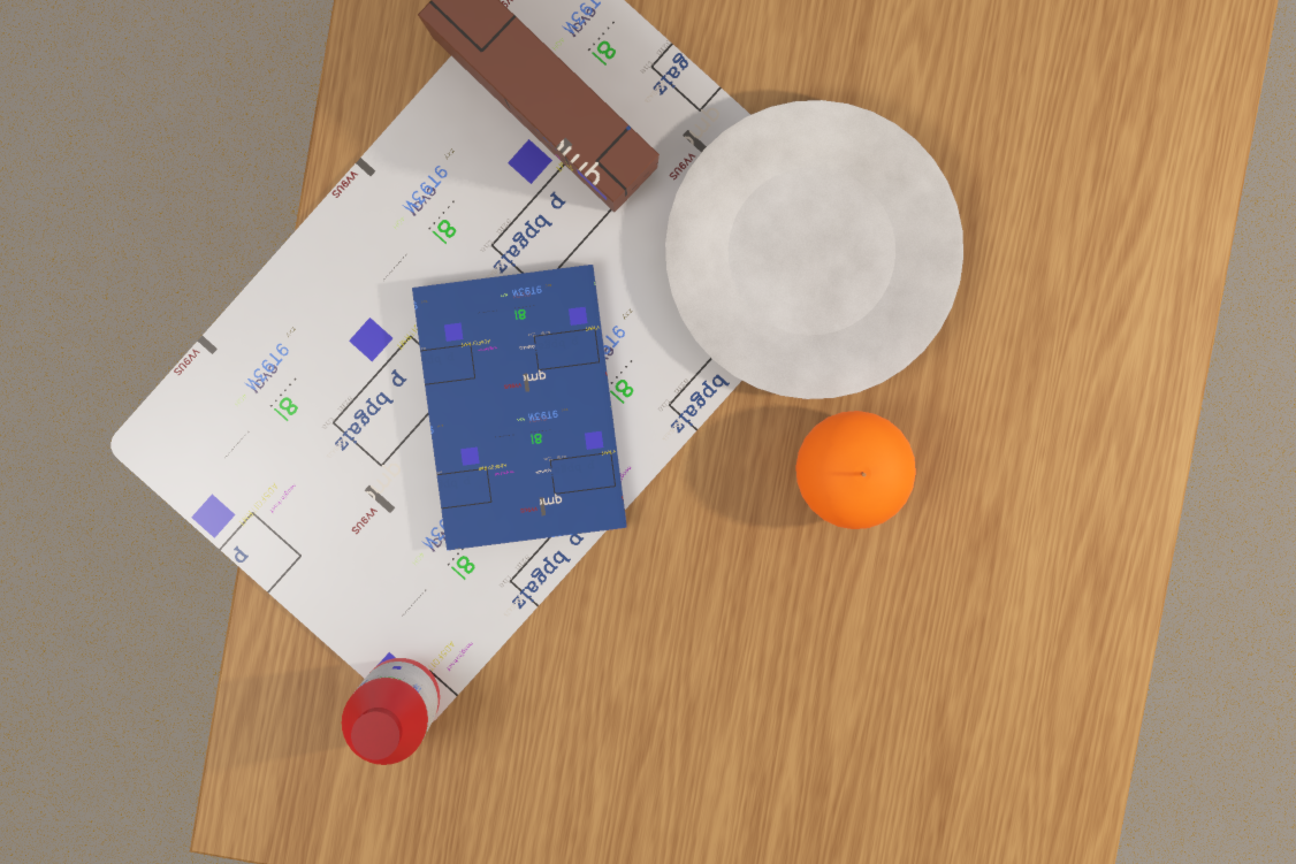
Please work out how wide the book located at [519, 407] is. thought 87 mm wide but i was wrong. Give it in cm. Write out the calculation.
Depth ~ 123.6 cm
Endpoints: (430, 419), (609, 396)
Size in pixels = sqrt((609 - 430)**2 + (419 - 396)**2) = 180 px
Focal length ~ 1840 px
Physical size = depth * size in pixels / focal length = 123.6 * 180 / 1840 = 12.1 cm
